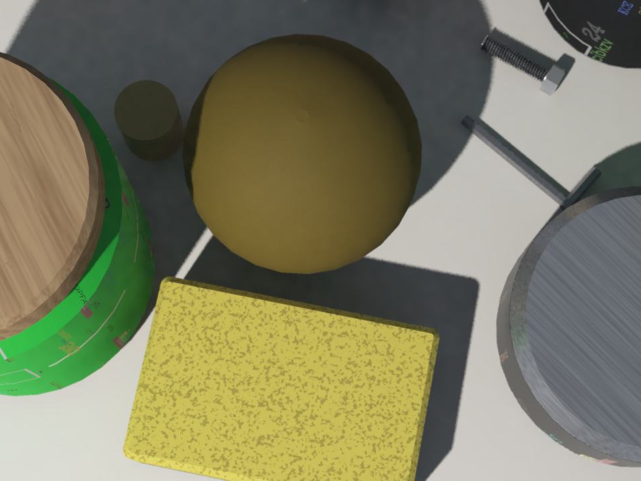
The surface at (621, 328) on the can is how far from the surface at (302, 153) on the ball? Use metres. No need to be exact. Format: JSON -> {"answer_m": 0.11}
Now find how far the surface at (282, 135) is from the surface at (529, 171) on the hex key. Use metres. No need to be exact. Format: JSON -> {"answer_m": 0.11}
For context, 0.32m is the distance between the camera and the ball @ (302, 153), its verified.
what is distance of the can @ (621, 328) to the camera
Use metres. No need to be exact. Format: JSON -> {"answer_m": 0.35}
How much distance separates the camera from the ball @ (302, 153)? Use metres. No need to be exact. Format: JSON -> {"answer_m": 0.32}
